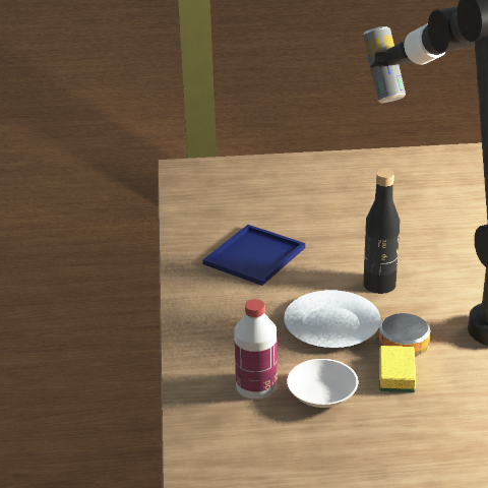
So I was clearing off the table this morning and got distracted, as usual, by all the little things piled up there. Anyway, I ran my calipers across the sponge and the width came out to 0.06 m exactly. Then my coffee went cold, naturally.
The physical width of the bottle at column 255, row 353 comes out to 0.07 m.
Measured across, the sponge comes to 0.06 m.
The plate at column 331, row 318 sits 2.06 m from the camera.
